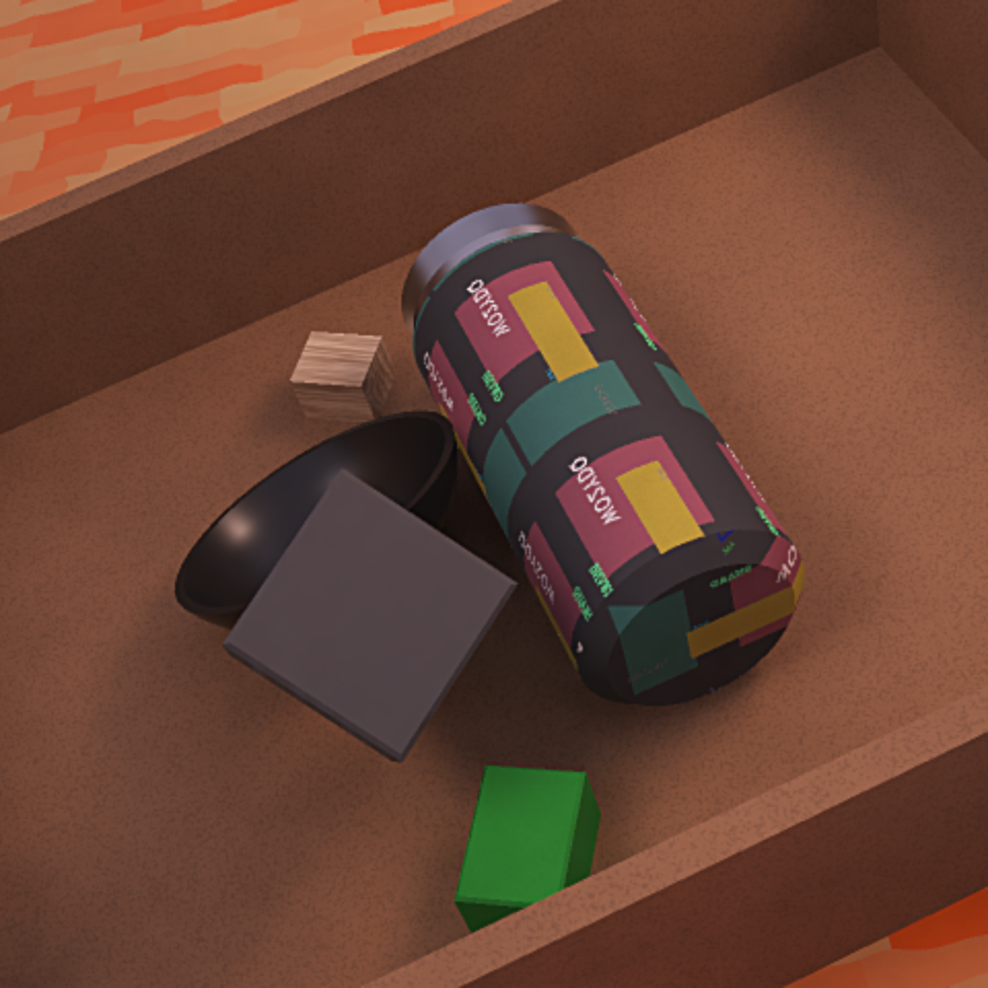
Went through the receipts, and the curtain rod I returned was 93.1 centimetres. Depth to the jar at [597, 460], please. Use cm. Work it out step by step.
Real span ≈ 6.2 cm
Edge pixels: (493, 507), (695, 395)
Span in pixels = sqrt((695 - 493)^2 + (507 - 395)^2) = 231 px
Focal length ≈ 1830 px
Distance = focal length * real span / span in pixels = 1830 * 6.2 / 231 = 49.1 cm
